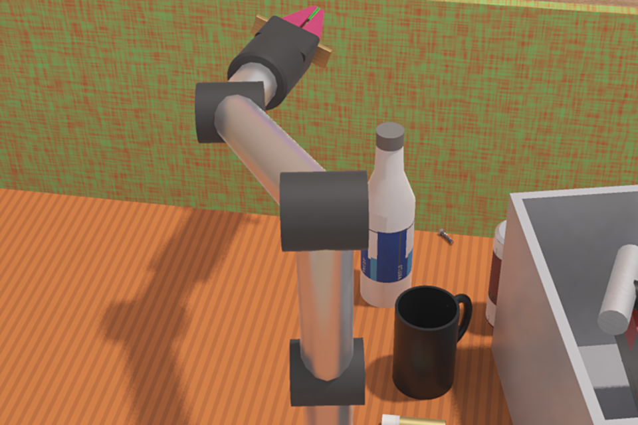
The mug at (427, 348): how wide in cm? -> 6.7 cm.
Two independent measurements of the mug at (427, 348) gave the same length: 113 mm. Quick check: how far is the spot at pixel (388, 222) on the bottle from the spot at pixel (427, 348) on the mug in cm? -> 14.3 cm.
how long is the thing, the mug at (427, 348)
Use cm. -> 11.3 cm.
